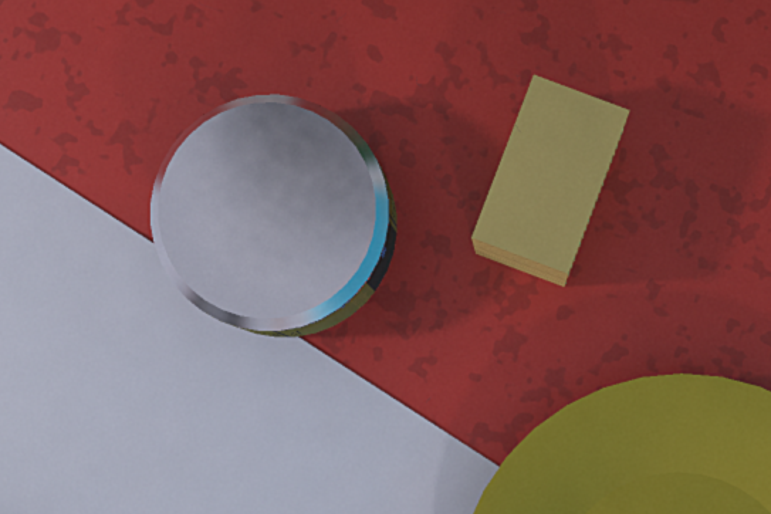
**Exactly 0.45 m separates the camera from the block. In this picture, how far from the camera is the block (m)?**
0.45 m

